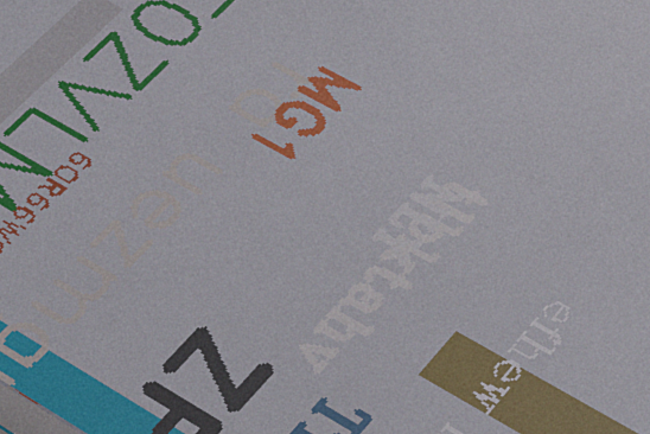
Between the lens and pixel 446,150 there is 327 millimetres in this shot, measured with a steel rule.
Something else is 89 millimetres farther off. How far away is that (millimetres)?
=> 416 millimetres
